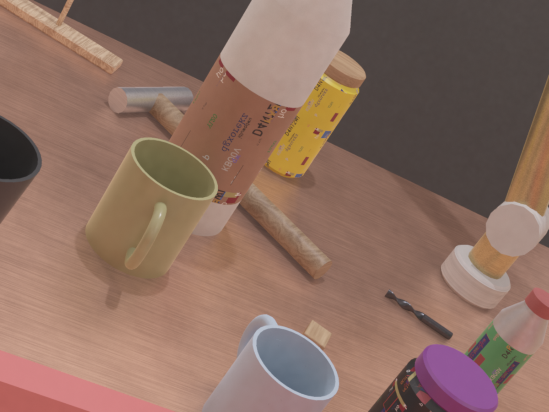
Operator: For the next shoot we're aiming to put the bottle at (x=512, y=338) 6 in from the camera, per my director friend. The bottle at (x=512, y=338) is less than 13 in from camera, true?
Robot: No.
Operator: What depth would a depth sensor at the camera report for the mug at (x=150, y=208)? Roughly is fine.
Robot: Roughly 32 in.
